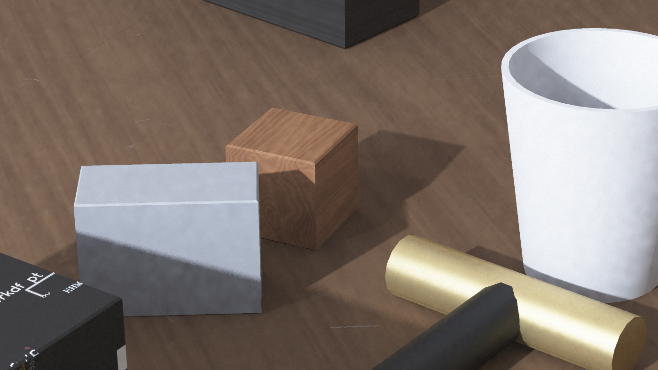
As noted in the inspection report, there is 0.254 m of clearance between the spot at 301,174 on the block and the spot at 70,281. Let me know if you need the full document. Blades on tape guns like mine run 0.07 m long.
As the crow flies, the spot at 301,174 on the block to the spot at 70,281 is 0.254 m.
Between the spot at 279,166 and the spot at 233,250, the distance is 0.074 m.
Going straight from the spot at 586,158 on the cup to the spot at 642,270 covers 0.077 m.
